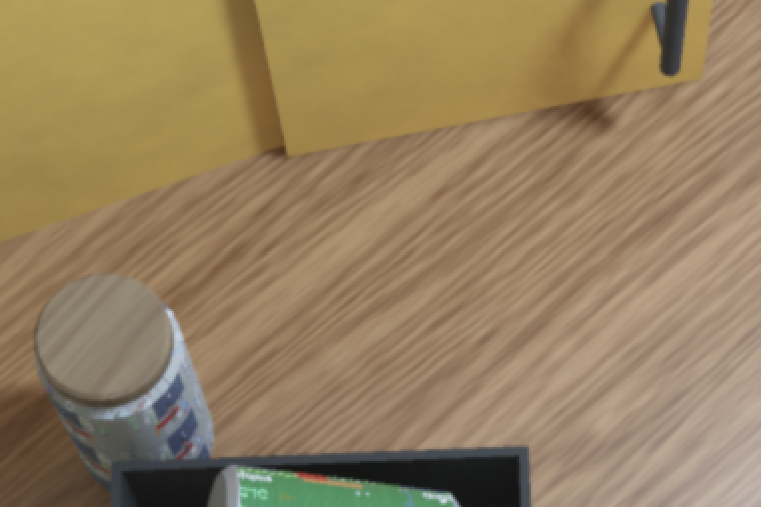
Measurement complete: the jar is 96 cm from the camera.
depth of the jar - 96 cm
